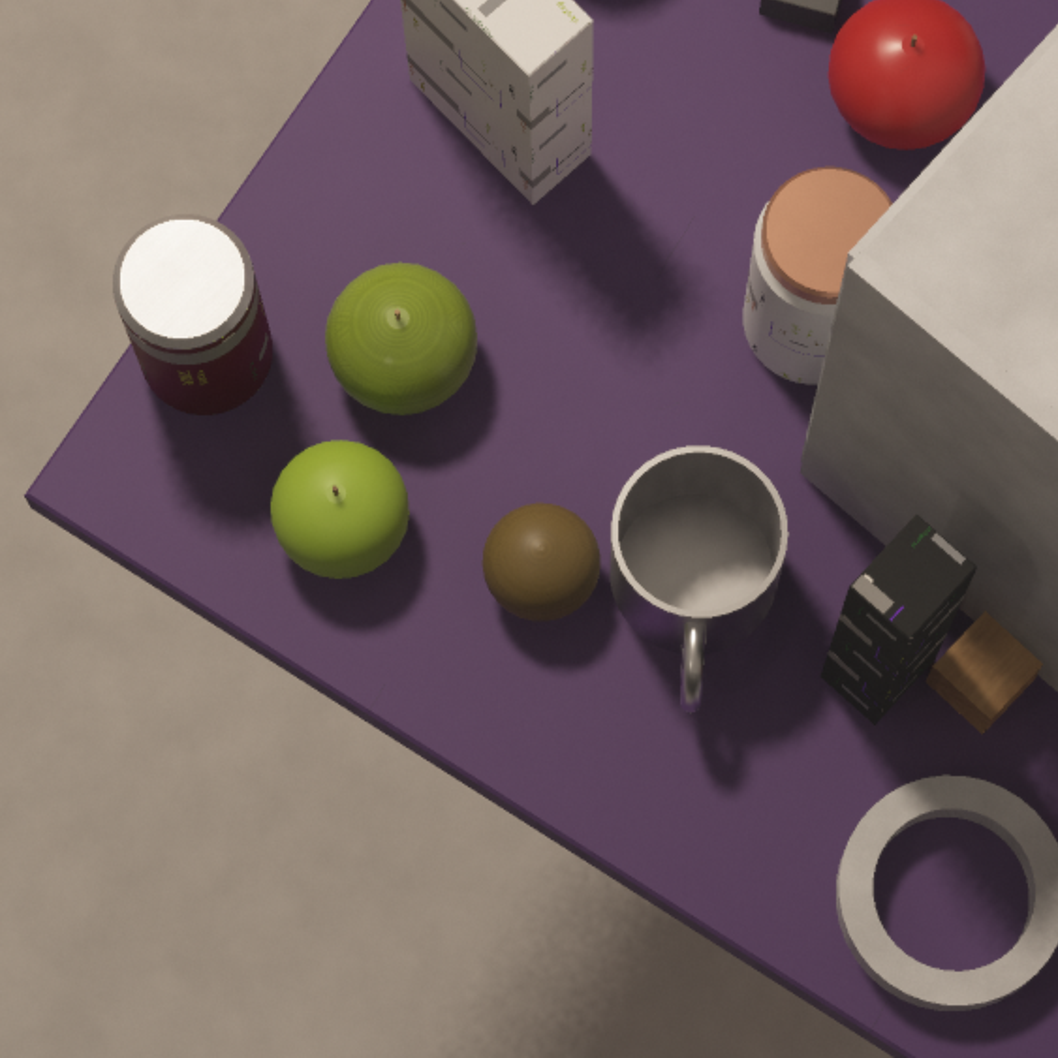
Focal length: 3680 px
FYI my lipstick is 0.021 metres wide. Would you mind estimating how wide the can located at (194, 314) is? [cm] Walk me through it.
Distance: about 170.5 cm
Endpoints: (128, 337), (258, 293)
Apparent size = sqrt((258 - 128)^2 + (337 - 293)^2) = 137 px
Actual size = distance * apparent size / focal length = 170.5 * 137 / 3680 = 6.3 cm
